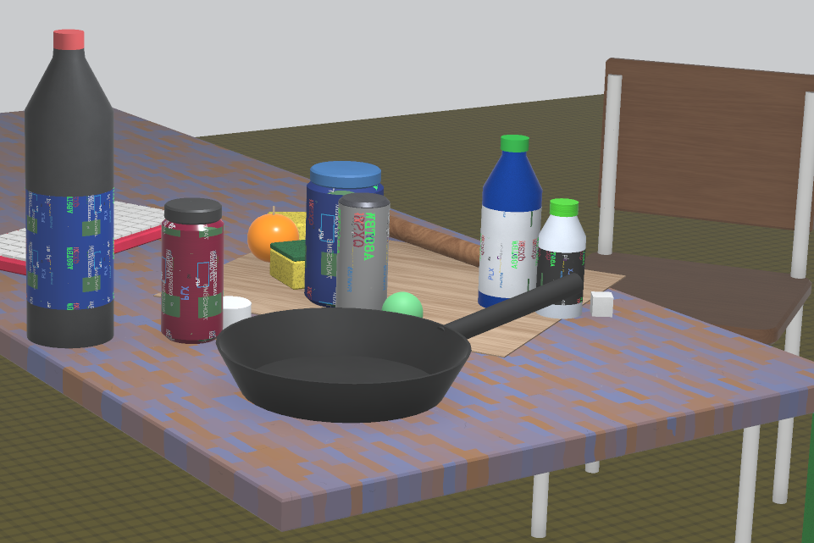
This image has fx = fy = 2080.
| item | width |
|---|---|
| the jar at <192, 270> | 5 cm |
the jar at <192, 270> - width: 5 cm
